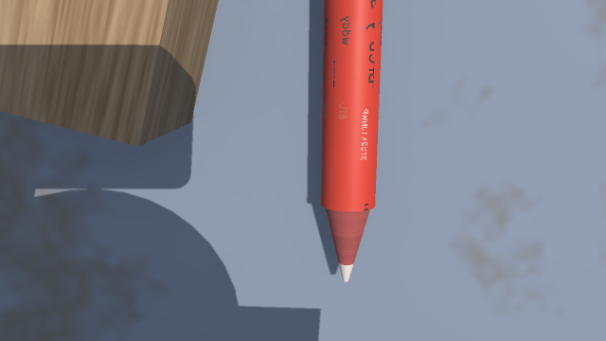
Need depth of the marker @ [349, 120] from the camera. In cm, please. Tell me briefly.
Roughly 12.1 centimeters.

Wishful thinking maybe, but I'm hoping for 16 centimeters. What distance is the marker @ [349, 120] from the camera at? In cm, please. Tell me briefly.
12.1 centimeters.

